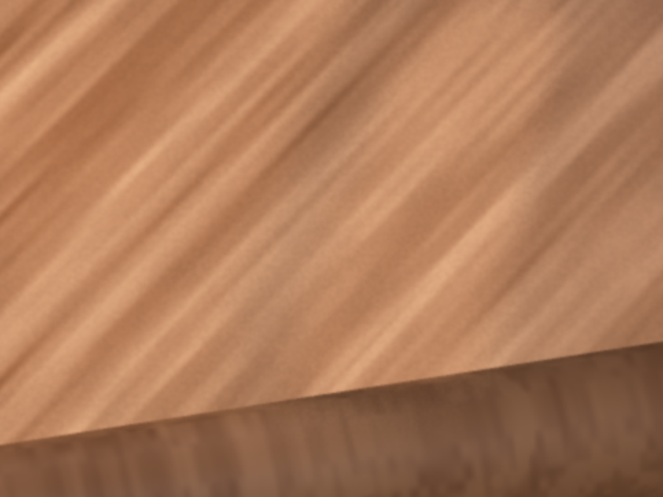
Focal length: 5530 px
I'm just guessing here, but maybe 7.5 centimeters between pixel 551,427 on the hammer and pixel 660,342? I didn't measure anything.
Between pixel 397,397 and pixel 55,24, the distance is 9.5 centimeters.
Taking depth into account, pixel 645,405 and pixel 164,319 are 7.9 centimeters apart.
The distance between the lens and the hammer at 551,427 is 81.1 centimeters.
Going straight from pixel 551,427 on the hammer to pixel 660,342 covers 2.6 centimeters.
